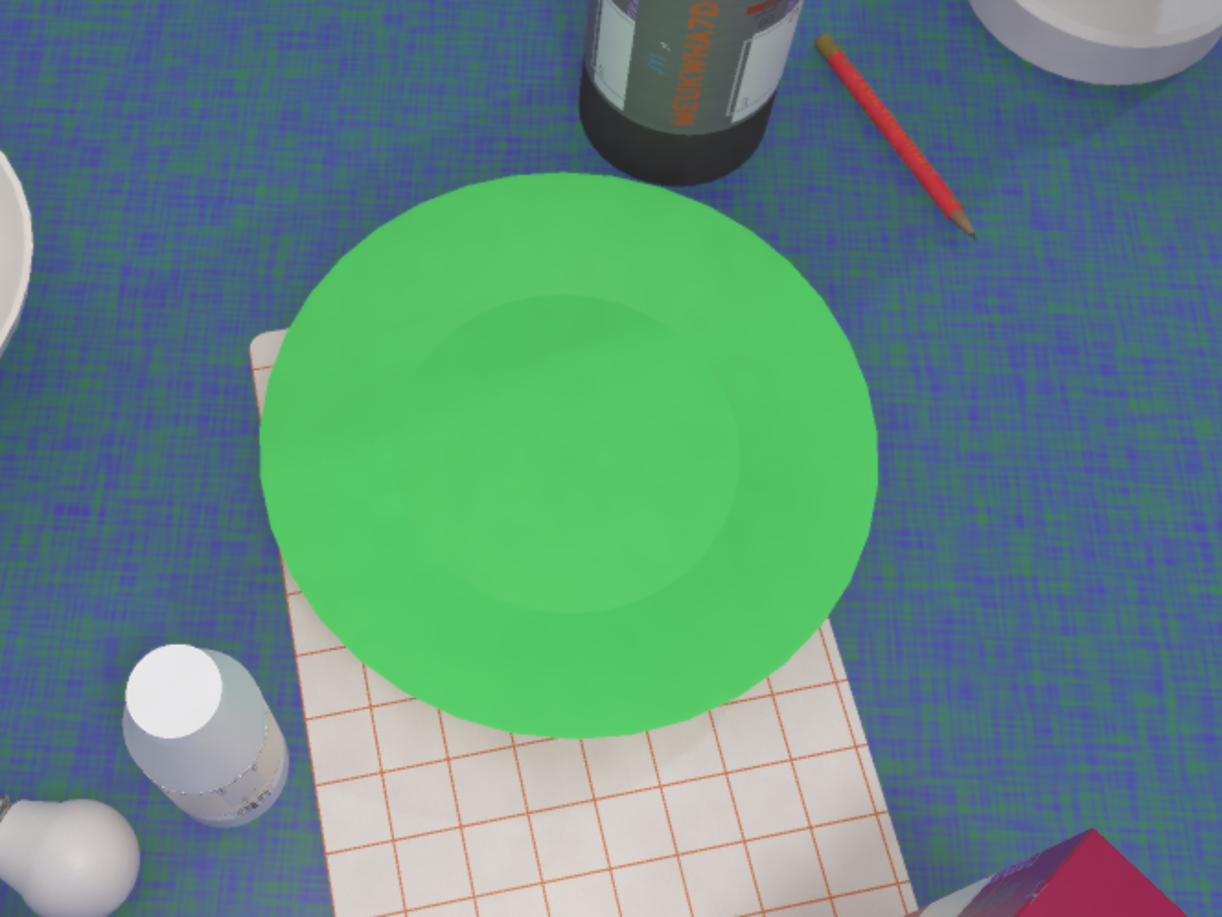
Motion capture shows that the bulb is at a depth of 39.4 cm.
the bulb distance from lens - 39.4 cm
